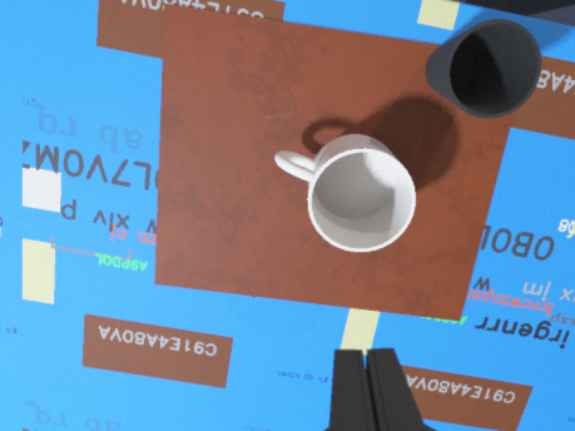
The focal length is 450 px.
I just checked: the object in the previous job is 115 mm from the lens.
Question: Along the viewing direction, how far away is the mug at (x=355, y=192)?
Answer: Approx. 453 mm

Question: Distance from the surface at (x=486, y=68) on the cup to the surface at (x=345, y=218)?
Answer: Approx. 196 mm

